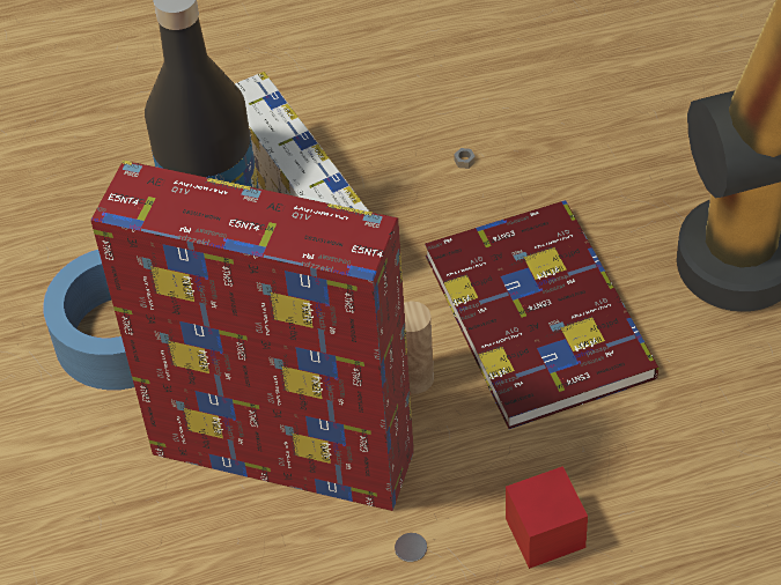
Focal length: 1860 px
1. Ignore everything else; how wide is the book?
The physical width of the book comes out to 0.4 ft.
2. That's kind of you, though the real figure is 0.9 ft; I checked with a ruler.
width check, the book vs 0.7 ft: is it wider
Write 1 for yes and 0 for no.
1
